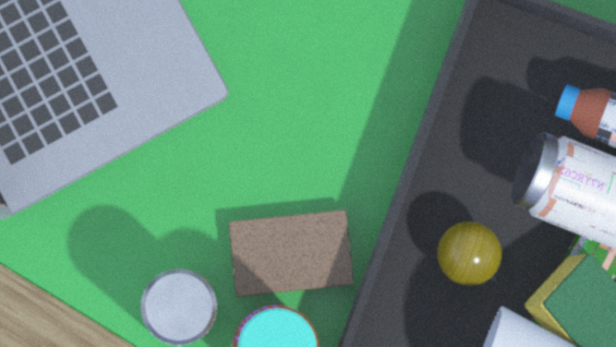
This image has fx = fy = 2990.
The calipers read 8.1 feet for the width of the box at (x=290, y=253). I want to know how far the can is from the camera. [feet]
8.5 feet.

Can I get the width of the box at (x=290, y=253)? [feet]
It looks closer to 0.2 feet, so I'd double-check that 8.1 feet.

